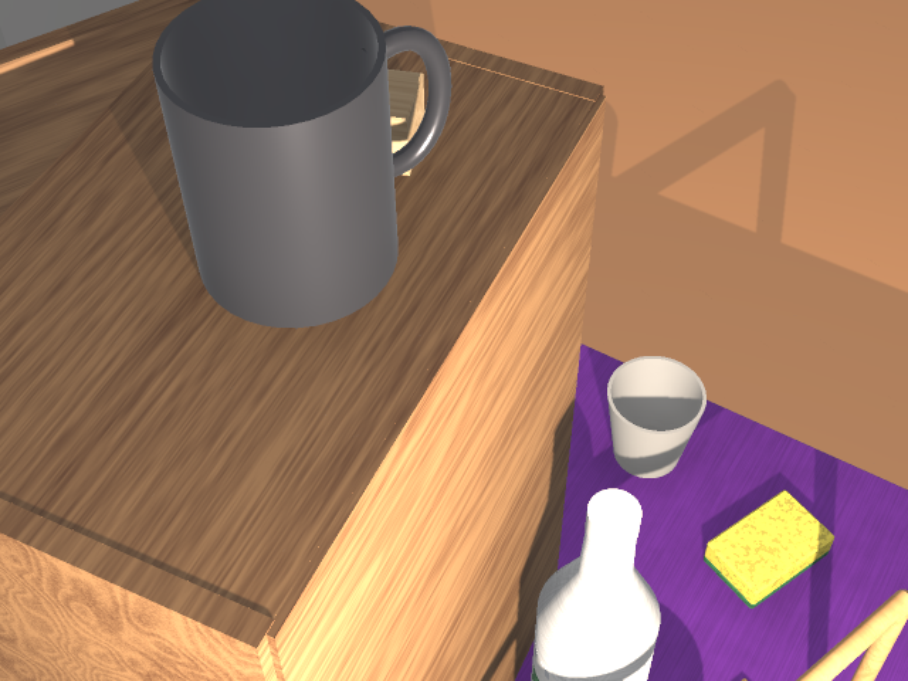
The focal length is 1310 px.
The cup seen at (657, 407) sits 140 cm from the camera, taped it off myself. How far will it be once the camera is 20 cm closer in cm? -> 120 cm.
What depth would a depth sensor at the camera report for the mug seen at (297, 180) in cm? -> About 61.1 cm.
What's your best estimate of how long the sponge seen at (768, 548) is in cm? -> About 11.3 cm.
